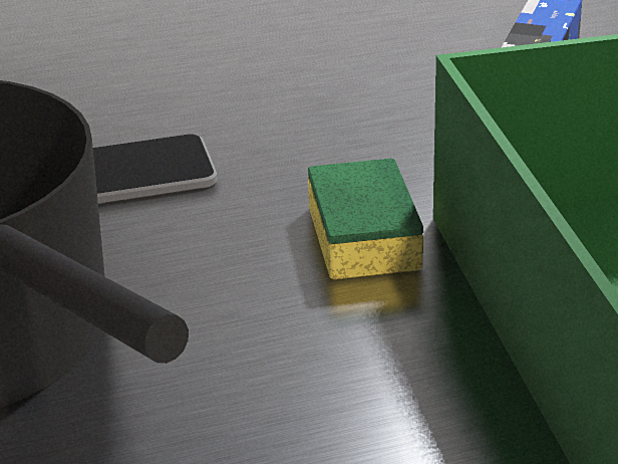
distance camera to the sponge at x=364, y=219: 87.4 cm
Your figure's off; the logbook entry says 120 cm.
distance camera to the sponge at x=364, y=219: 120 cm
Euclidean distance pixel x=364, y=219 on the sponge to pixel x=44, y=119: 28.4 cm
